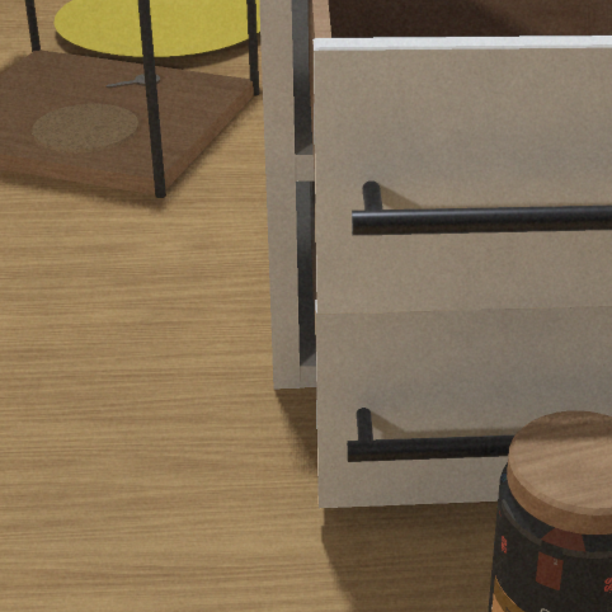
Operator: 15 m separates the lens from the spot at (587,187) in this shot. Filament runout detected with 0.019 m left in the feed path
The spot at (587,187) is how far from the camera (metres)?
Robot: 15 m can't be right. It looks like about 0.544 m.
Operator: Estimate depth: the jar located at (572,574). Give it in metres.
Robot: roughly 0.519 m
